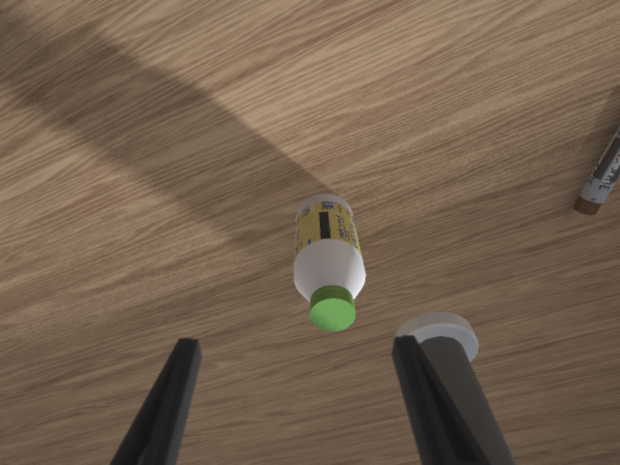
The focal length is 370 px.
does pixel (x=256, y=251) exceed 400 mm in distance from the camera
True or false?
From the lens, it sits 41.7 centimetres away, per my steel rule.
true

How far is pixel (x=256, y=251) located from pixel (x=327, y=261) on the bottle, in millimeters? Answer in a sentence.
It comes to 147 mm.

